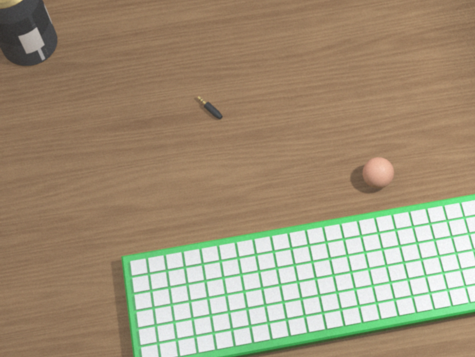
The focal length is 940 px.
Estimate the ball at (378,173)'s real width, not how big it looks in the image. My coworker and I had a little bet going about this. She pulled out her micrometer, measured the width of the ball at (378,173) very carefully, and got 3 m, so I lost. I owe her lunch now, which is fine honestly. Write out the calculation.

3 m can't be right, so I'll go by the picture.
Depth ~ 102.6 cm
Endpoints: (367, 183), (389, 162)
Span in the image = sqrt((389 - 367)**2 + (183 - 162)**2) = 30 px
Physical span = depth * span in the image / focal length = 102.6 * 30 / 940 = 3.3 cm
